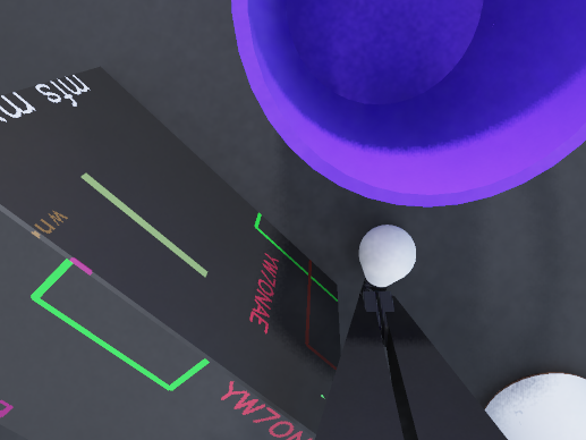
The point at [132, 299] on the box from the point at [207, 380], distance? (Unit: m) Looks like 0.033 metres.
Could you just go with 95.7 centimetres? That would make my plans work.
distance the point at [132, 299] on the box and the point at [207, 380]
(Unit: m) It comes to 0.033 metres.
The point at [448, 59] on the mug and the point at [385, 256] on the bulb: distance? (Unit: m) I'd say 0.086 metres.
